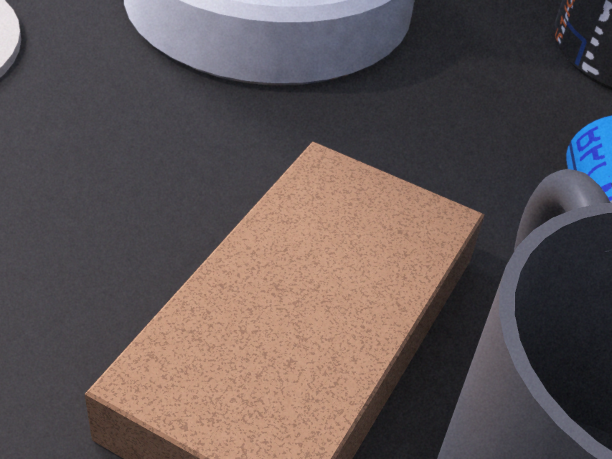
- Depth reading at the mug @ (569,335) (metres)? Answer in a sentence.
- The range from the camera to the mug @ (569,335) is 0.222 m.
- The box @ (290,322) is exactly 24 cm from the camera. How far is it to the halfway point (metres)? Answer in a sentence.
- That would be 0.12 m.
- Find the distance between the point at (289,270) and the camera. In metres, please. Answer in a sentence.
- The z-distance from the camera to the point at (289,270) is 0.253 m.
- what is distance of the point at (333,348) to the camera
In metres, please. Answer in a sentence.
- Seen from the camera, the point at (333,348) lies at a depth of 0.235 m.
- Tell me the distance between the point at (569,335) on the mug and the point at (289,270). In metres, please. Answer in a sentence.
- A straight line from the point at (569,335) on the mug to the point at (289,270) would be 0.077 m long.
